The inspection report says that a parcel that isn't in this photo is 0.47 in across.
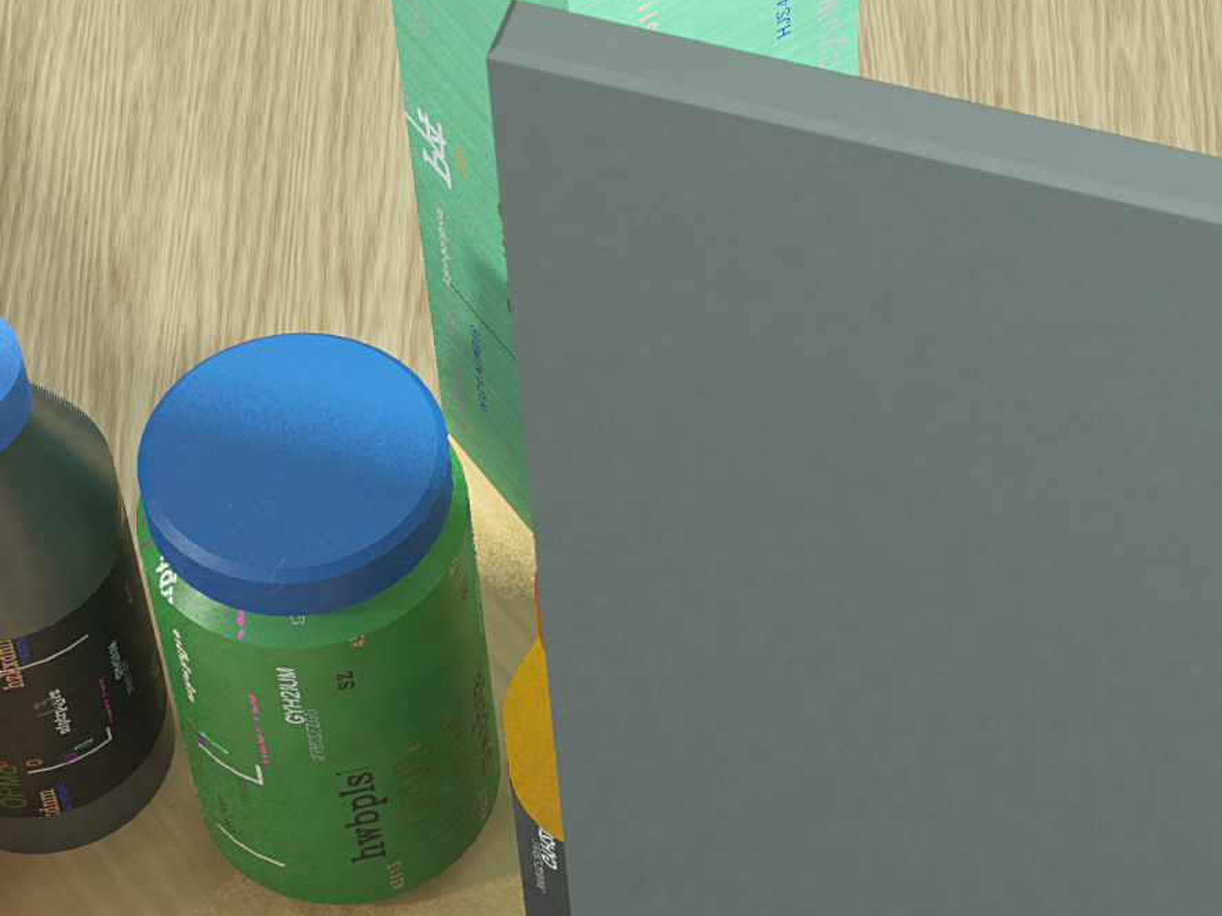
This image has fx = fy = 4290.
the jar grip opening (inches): 2.4
